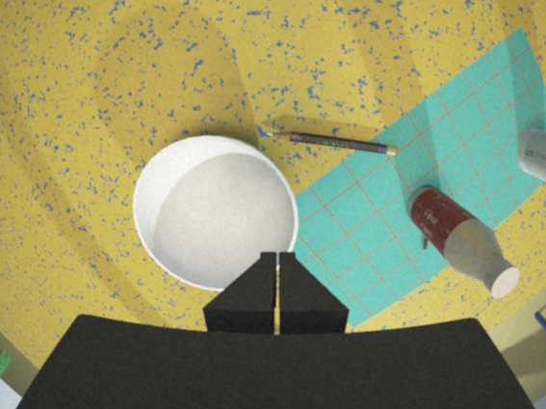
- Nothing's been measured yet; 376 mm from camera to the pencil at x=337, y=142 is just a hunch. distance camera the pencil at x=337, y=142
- 291 mm
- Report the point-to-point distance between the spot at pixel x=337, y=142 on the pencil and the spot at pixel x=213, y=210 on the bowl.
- 156 mm
